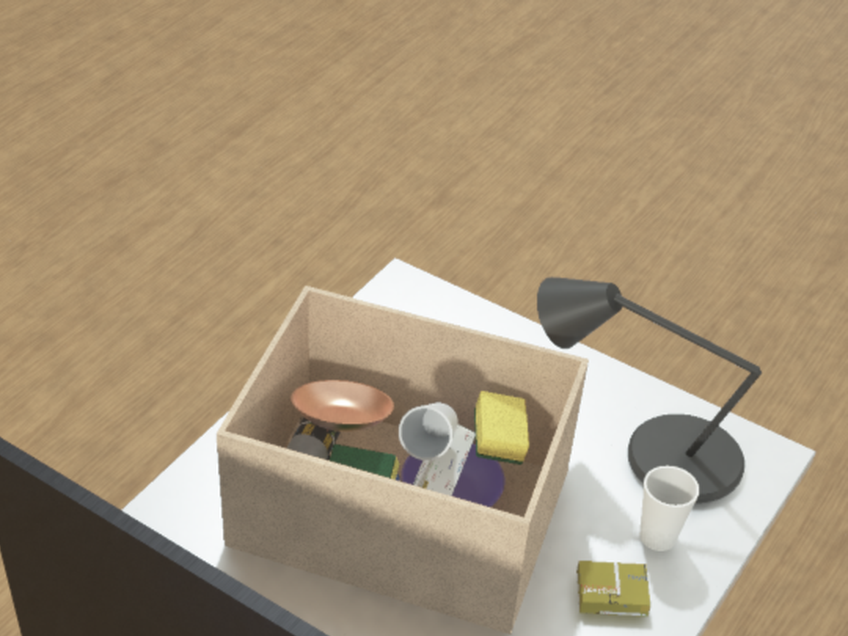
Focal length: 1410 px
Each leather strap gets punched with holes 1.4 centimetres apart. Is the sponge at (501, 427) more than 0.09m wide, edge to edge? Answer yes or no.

No.

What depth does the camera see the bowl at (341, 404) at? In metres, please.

1.93m.

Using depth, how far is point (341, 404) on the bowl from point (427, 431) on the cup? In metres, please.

0.14m.

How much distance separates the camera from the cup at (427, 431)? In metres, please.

1.85m.

